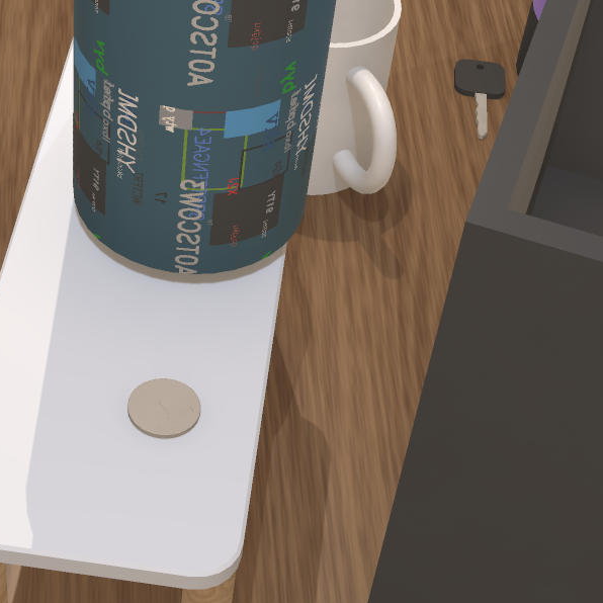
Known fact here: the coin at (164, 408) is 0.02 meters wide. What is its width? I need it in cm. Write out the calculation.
True span = 2.0 cm (as stated)
Answer: 2.0 cm
